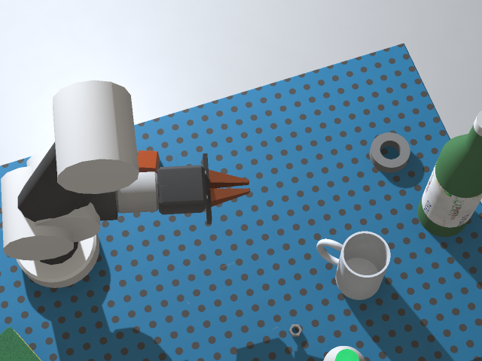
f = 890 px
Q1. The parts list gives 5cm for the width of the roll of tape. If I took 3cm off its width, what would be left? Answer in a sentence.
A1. Going by the figure you gave, it's 2cm.

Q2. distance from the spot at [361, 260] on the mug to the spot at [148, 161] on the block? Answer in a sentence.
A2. It comes to 31cm.

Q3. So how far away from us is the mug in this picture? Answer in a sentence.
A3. The depth is 115cm.

